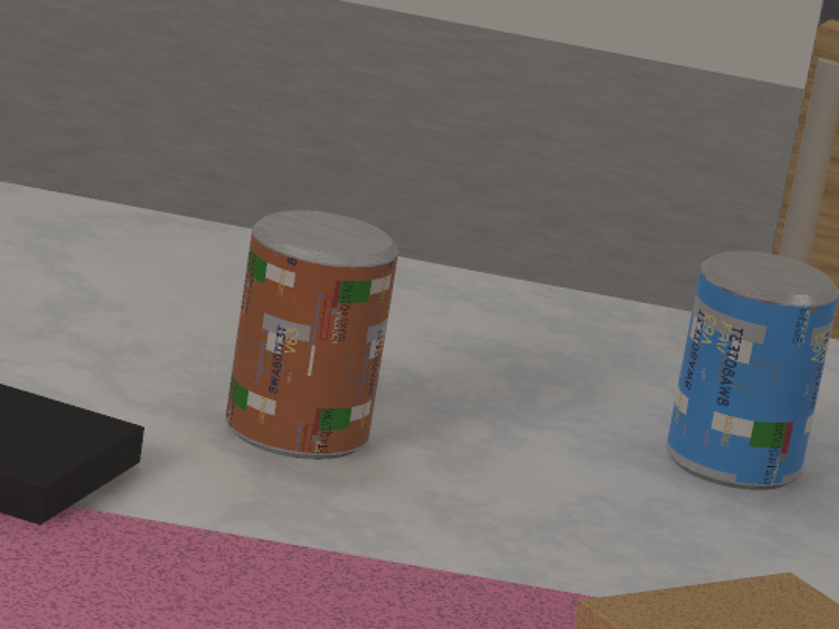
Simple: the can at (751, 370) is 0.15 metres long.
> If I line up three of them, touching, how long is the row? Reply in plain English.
That comes to 0.45 metres.
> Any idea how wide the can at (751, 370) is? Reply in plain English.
In reality, the can at (751, 370) is 0.09 metres wide.
